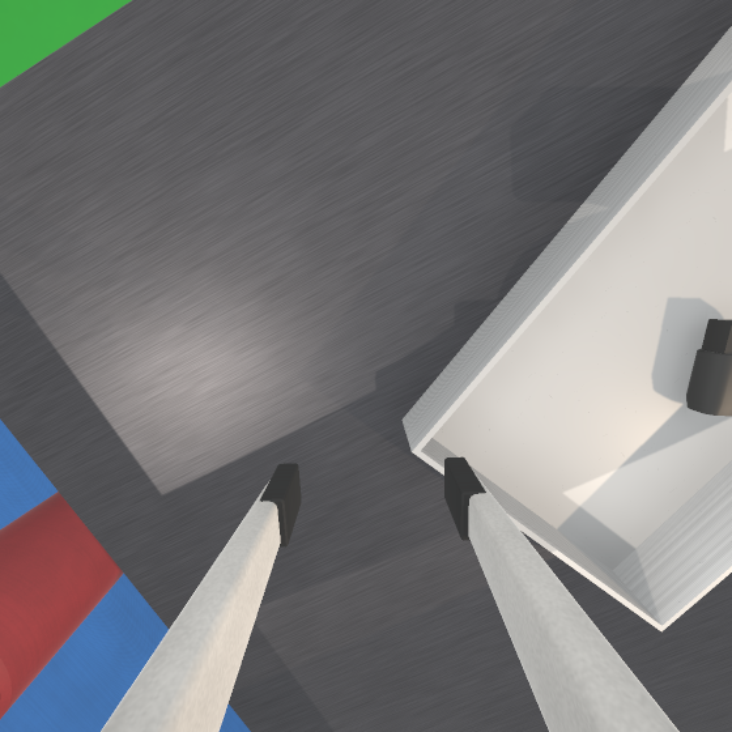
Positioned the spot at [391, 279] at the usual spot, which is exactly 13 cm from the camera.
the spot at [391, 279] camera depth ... 13 cm.
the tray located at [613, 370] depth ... 13.6 cm.
